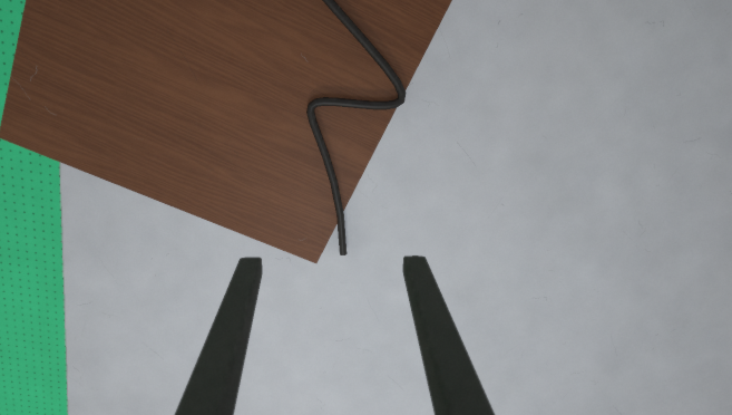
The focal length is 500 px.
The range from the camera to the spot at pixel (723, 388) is 565 mm.
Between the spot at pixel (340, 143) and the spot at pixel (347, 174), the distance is 28 mm.
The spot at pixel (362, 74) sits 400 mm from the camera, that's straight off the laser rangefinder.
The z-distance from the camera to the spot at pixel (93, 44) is 370 mm.
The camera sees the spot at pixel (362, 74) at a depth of 400 mm.
